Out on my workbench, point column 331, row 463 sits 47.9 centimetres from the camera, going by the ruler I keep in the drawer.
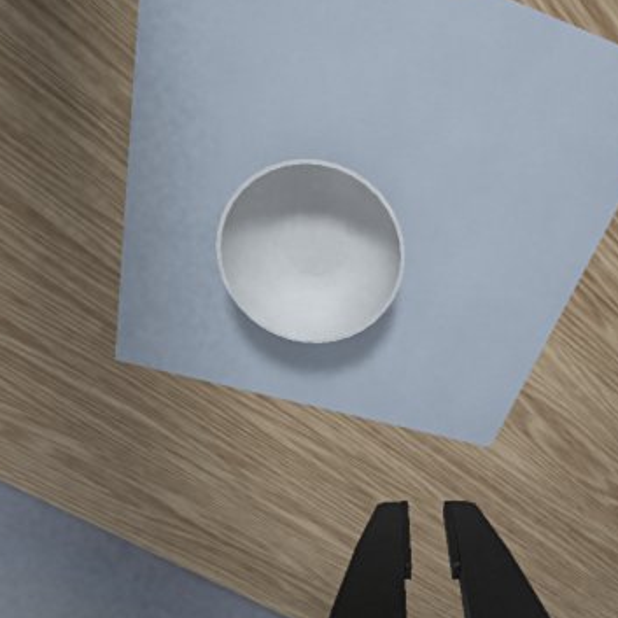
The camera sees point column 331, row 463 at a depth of 47.9 centimetres.
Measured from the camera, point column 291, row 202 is 37.7 centimetres away.
